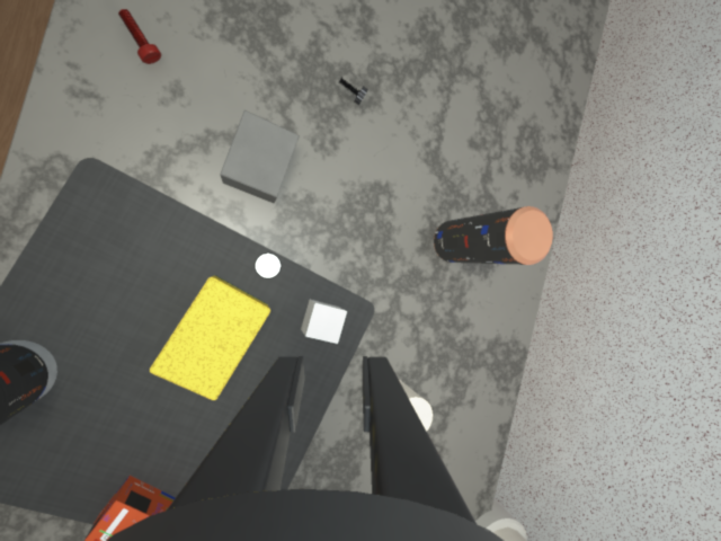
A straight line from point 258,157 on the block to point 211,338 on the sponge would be 17.5 centimeters long.
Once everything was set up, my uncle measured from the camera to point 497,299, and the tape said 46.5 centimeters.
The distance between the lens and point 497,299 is 46.5 centimeters.
